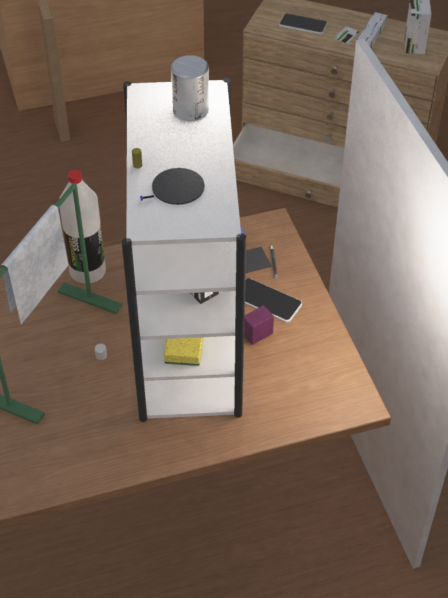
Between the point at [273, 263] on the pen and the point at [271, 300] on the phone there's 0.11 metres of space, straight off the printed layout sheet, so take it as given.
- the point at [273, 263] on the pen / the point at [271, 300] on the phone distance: 0.11 metres
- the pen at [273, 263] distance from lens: 2.37 metres
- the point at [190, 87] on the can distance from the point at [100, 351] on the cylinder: 0.59 metres
